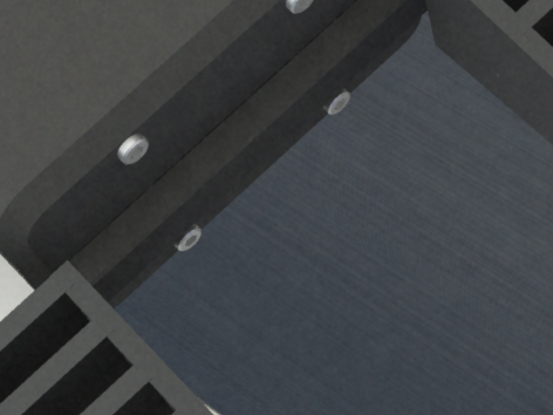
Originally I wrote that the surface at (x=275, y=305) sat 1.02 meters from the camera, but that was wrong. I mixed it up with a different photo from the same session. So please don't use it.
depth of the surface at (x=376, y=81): 1.04 meters
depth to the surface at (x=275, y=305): 1.23 meters
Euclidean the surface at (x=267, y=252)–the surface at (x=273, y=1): 0.91 meters
